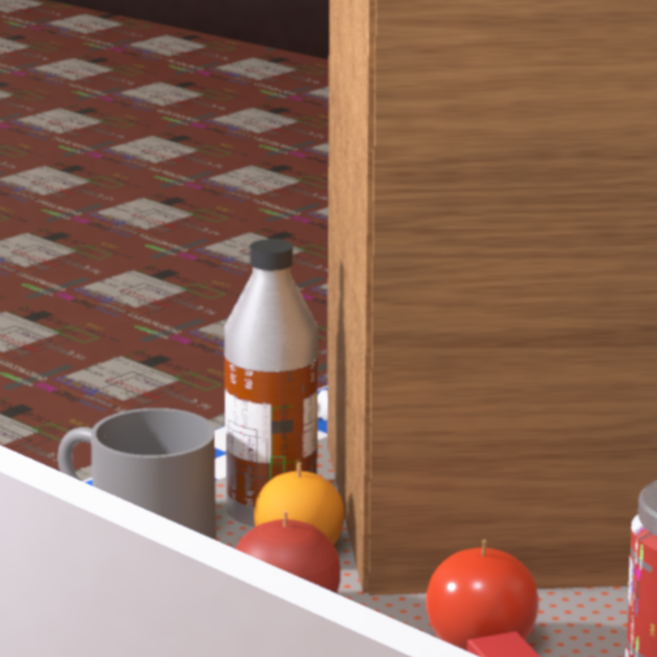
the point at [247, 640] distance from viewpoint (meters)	1.23
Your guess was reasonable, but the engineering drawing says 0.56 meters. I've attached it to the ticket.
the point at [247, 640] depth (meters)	0.56
